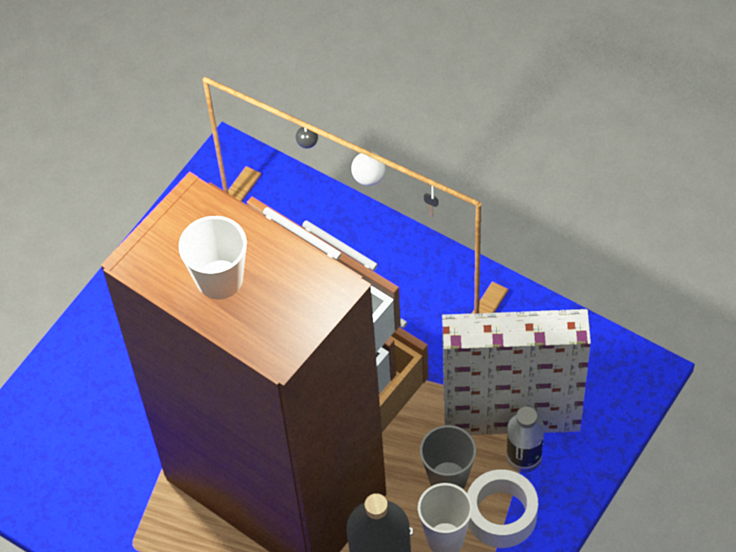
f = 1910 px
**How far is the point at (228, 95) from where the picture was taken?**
about 4.34 meters

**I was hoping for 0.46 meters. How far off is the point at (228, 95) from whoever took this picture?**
about 4.34 meters

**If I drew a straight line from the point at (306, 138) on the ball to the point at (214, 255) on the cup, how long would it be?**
about 0.51 meters

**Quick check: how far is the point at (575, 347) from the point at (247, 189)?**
about 0.74 meters

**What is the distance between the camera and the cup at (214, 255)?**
about 2.43 meters

